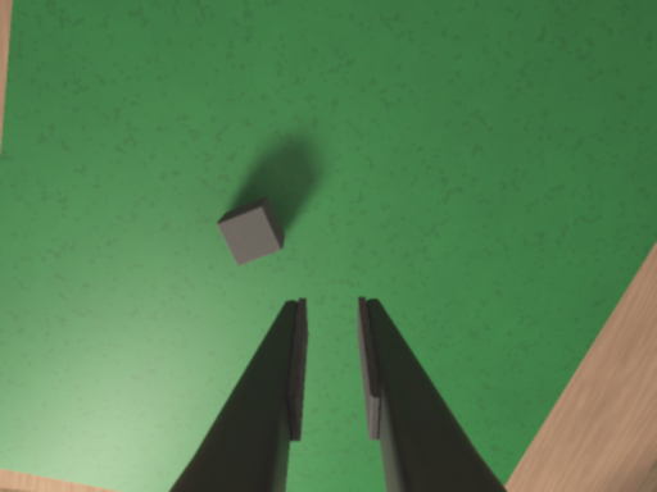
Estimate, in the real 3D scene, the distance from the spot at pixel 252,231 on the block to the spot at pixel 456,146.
13.7 cm
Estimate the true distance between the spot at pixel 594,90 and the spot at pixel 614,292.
14.5 cm
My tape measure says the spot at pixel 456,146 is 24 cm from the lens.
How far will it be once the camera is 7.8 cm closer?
16.2 cm
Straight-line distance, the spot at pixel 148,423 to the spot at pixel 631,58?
41.2 cm
